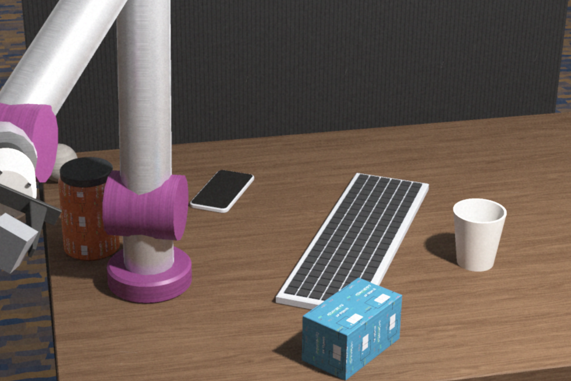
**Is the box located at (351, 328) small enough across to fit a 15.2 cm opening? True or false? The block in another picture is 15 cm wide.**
true

